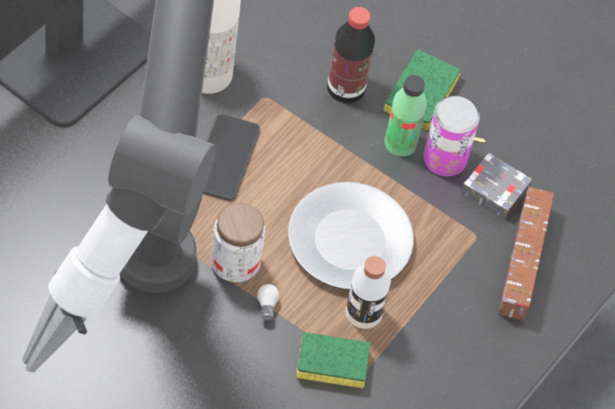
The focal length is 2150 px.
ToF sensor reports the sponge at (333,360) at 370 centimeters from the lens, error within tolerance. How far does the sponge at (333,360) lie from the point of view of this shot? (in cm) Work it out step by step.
Distance = 370.0 cm (as stated)
No estimate is needed, so the answer is 370.0 cm.
